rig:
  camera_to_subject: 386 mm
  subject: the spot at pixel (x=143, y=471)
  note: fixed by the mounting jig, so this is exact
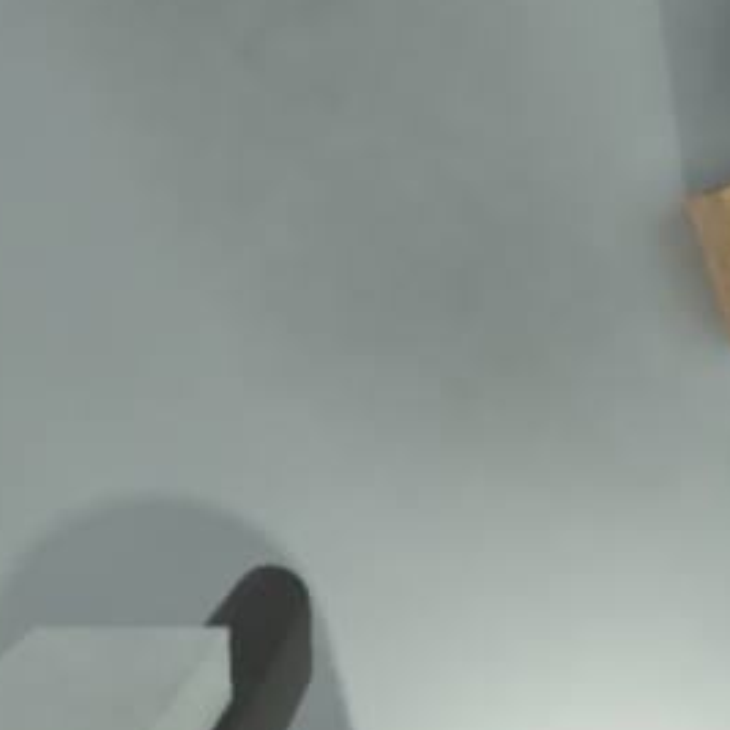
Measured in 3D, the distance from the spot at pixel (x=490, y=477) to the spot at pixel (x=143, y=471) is 121 mm.
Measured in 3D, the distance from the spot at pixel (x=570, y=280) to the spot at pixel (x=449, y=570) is 110 mm.
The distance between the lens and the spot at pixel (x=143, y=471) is 386 mm.
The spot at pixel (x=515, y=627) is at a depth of 377 mm.
